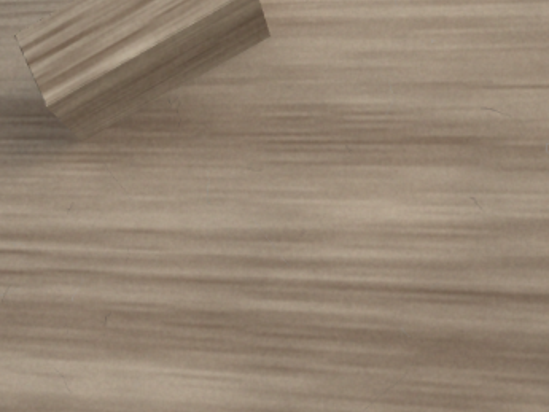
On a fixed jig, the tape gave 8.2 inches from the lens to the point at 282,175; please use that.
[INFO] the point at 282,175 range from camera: 8.2 inches
